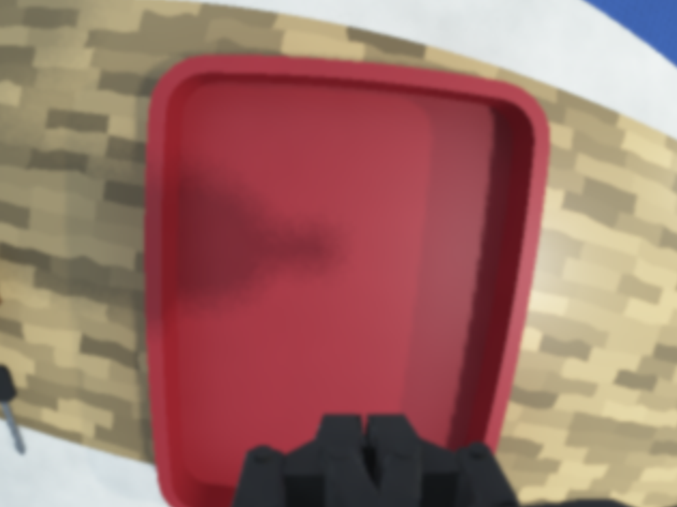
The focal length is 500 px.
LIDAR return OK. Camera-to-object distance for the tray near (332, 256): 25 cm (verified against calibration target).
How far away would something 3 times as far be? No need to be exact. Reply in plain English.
It works out to 75 cm.

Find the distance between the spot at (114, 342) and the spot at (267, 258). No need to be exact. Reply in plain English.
The segment joining the spot at (114, 342) and the spot at (267, 258) has a length of 10 cm.

